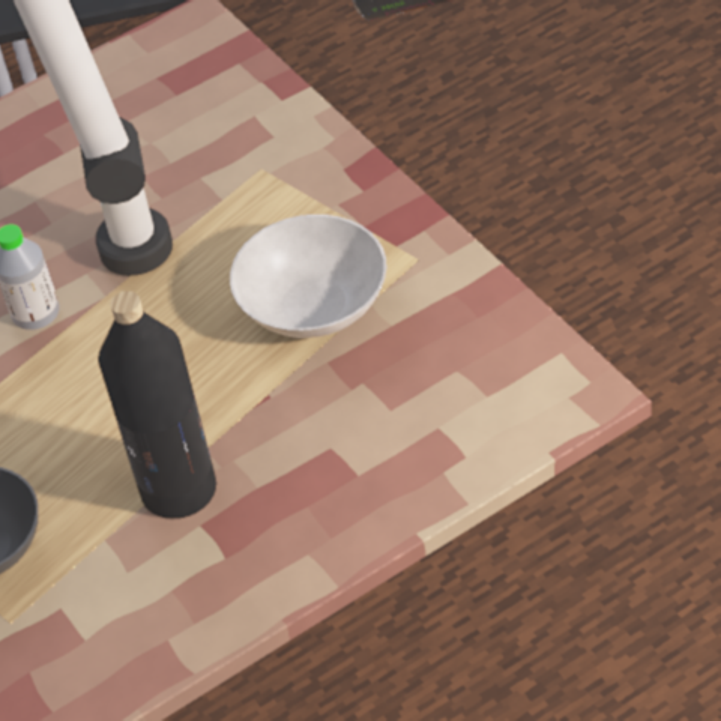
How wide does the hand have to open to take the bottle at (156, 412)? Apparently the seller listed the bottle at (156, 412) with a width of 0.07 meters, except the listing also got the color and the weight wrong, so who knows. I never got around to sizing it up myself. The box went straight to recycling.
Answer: around 0.08 meters
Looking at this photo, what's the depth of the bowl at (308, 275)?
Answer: around 2.26 meters
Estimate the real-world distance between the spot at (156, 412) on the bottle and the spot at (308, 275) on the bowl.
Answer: around 0.41 meters
